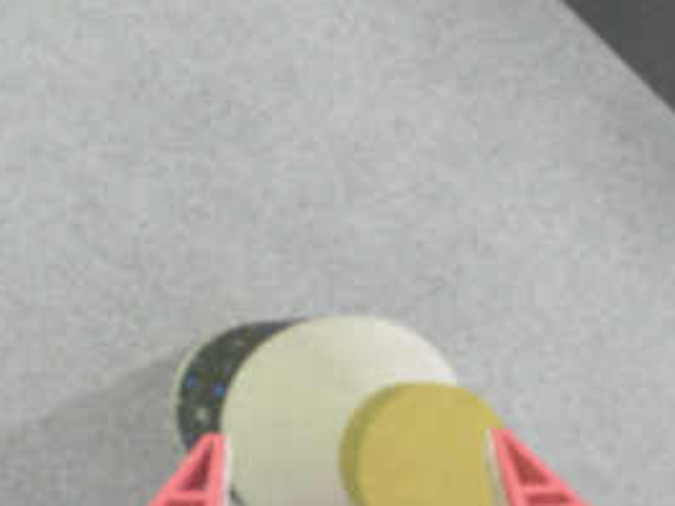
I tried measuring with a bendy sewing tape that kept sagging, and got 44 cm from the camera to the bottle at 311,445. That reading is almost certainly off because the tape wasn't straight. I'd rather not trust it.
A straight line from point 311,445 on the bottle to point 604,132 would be 23.5 cm long.
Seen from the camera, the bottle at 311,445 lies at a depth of 21.6 cm.
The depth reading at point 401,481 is 19.2 cm.
